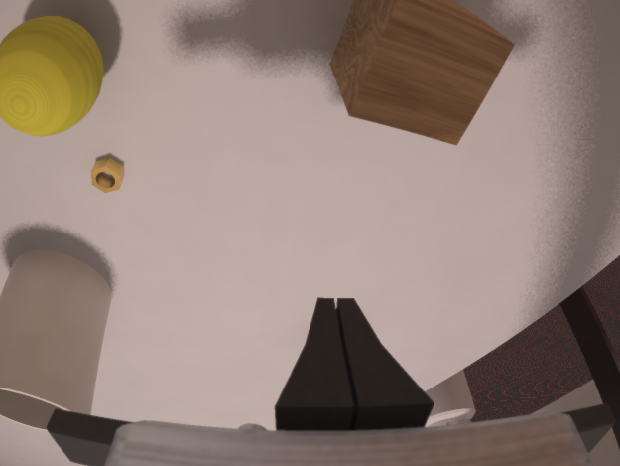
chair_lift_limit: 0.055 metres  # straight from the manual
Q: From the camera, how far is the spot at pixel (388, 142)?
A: 0.167 metres.
